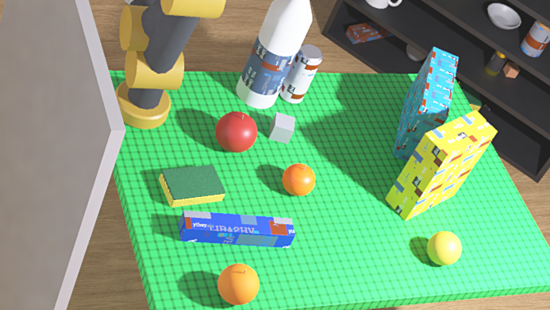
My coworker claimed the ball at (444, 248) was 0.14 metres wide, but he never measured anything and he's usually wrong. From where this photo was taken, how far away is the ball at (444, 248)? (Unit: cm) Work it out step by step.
Actual span ≈ 6.4 cm
Edge pixels: (427, 248), (460, 248)
Apparent span = 460 − 427 = 33 px
Focal length ≈ 1080 px
Distance from the camera = focal length × actual span / apparent span = 1080 × 6.4 / 33 = 209.5 cm
